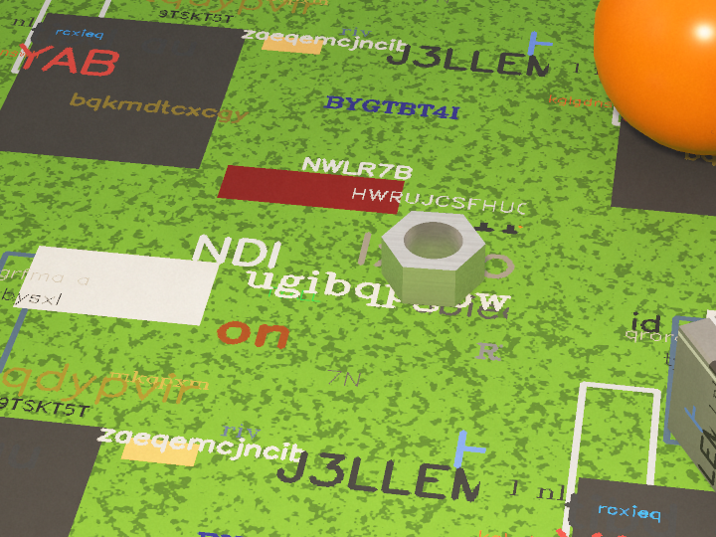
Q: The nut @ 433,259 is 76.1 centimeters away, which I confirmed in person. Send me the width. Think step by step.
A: Distance from the camera = 76.1 cm (as stated)
Edges: (381, 255), (484, 262)
Size in pixels = √((484 - 381)² + (262 - 255)²) = 103 px
Focal length ≈ 2250 px
Real size = distance from the camera × size in pixels / focal length = 76.1 × 103 / 2250 = 3.5 cm
